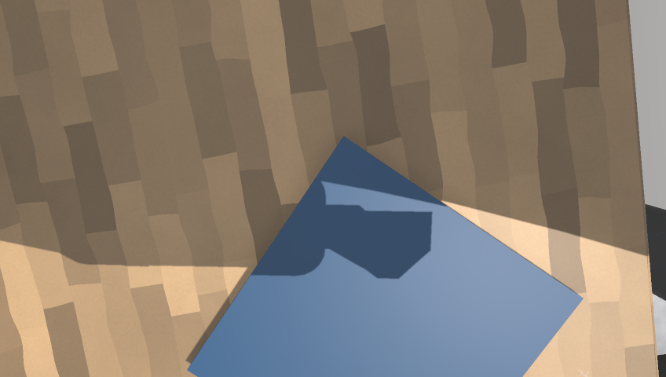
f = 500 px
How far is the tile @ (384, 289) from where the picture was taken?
0.171 metres.
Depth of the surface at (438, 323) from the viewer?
0.172 metres.
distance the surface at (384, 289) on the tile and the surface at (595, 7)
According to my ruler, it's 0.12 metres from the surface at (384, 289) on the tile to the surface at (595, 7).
0.12 metres.
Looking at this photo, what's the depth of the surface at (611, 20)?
0.169 metres.
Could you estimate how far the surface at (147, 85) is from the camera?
0.174 metres.
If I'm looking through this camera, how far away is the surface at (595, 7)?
0.169 metres.
